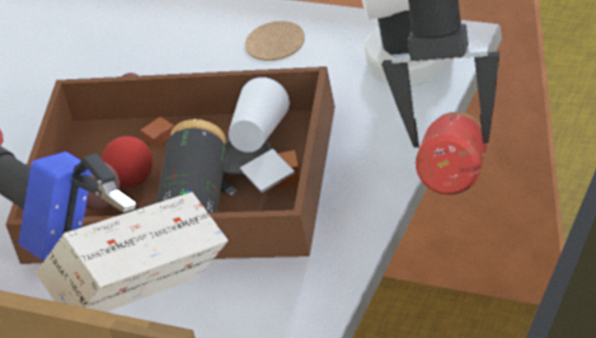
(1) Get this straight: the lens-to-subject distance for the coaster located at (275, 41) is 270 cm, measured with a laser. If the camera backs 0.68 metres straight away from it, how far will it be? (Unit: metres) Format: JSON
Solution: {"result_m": 3.38}
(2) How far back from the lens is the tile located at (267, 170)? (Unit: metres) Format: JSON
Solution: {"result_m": 2.43}
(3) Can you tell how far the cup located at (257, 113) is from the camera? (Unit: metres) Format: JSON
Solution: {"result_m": 2.45}
